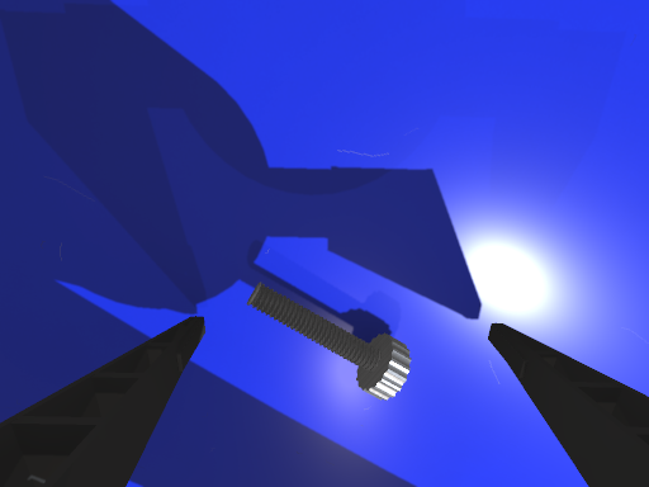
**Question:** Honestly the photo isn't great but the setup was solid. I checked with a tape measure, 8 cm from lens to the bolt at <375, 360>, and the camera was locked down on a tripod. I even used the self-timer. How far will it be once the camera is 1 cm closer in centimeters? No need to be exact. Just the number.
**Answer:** 7

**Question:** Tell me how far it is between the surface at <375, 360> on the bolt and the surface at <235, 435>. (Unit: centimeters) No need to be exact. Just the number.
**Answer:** 6

